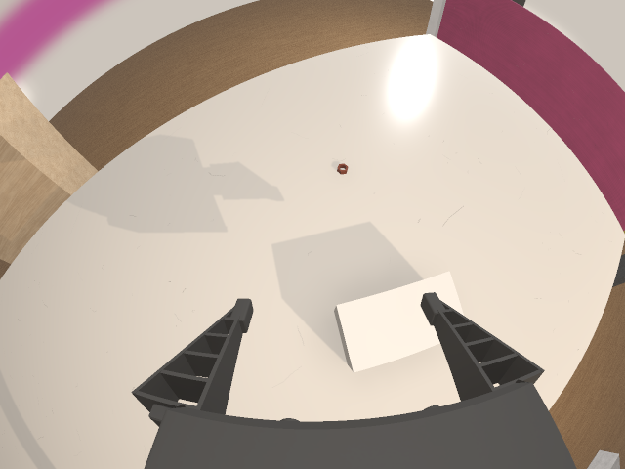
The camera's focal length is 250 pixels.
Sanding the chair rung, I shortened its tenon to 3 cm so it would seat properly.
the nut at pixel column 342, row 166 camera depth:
24.6 cm.
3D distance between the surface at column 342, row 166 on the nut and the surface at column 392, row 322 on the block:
16 cm.
